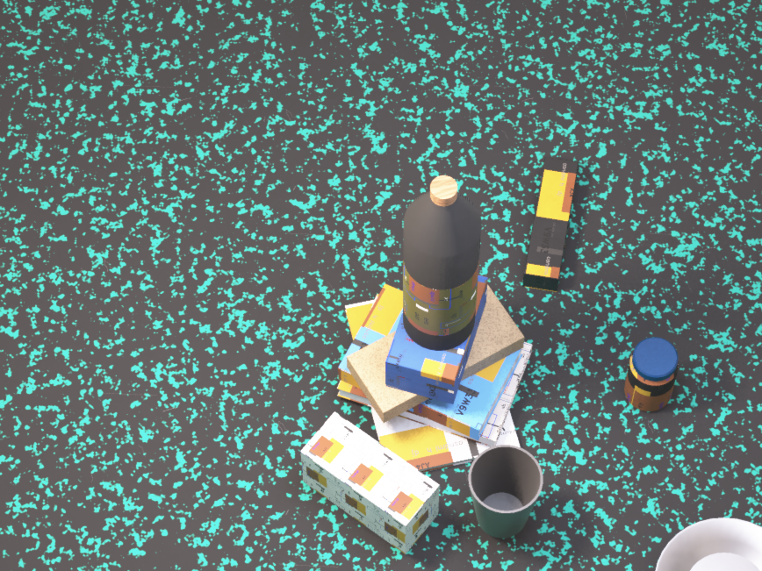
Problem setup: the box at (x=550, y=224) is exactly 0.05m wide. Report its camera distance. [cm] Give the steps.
Real size = 5.0 cm (given)
Opposite edges: (532, 221), (567, 227)
Size in pixels = sqrt((567 - 532)**2 + (227 - 221)**2) = 36 px
Focal length ~ 2270 px
Distance from the camera = focal length * real size / size in pixels = 2270 * 5.0 / 36 = 315.3 cm
